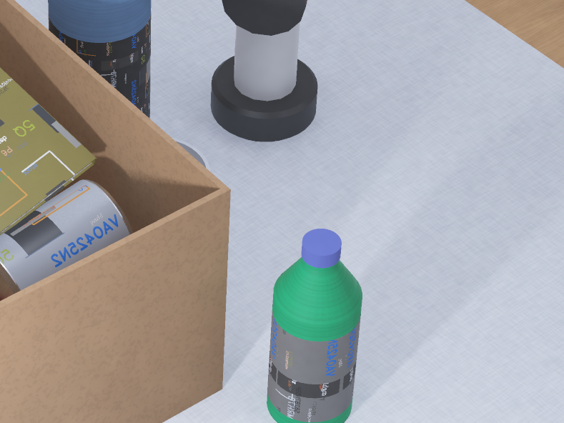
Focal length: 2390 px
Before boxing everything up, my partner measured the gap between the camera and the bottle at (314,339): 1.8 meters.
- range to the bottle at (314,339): 1.8 meters
